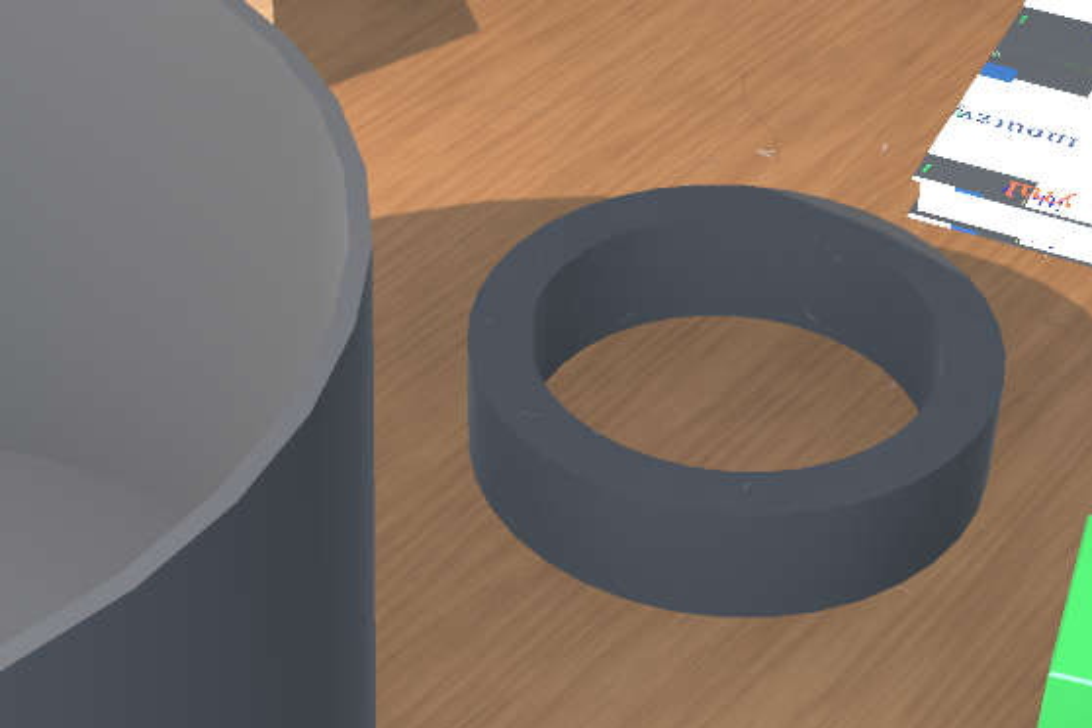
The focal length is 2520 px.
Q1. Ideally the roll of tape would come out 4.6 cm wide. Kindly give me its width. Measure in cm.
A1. Around 9.5 cm.

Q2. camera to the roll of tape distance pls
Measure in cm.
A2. Around 42.4 cm.

